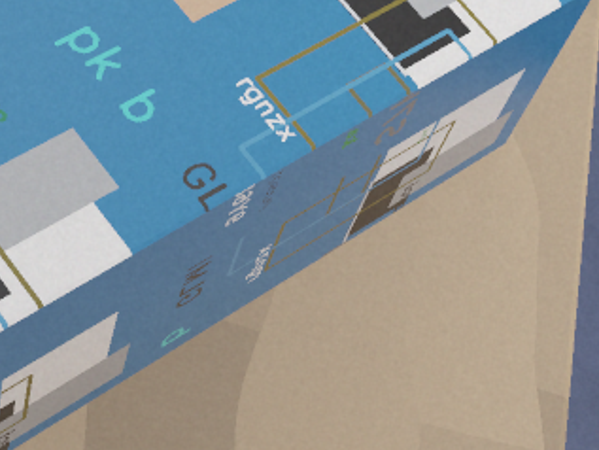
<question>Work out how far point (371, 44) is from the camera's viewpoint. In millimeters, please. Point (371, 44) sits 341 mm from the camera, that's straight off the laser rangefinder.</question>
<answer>341</answer>
